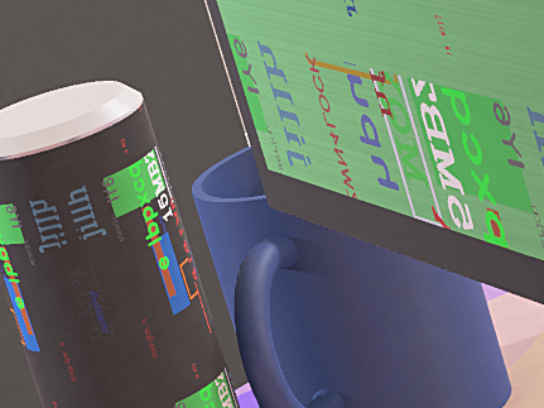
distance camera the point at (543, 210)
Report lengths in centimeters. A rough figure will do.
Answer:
About 70 centimeters.
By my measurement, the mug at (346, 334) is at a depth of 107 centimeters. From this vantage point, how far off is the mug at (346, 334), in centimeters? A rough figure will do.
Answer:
107 centimeters.
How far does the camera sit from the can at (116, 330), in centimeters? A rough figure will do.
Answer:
About 102 centimeters.
